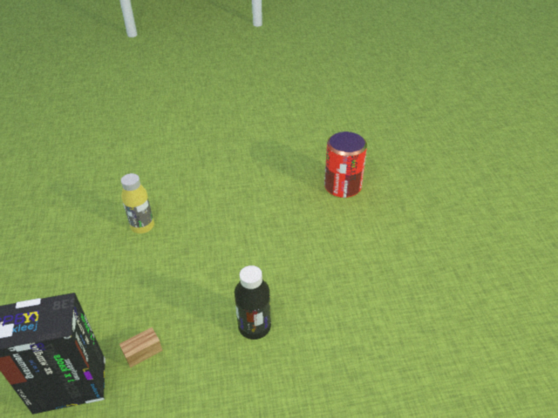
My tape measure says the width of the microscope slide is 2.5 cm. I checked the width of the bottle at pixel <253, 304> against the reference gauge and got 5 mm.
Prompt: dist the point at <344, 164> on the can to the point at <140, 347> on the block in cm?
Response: It comes to 47 cm.

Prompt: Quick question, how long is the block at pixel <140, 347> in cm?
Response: That's around 5 cm.

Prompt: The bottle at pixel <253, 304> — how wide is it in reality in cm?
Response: Roughly 5 cm. The 5 mm figure must have the wrong number or unit.

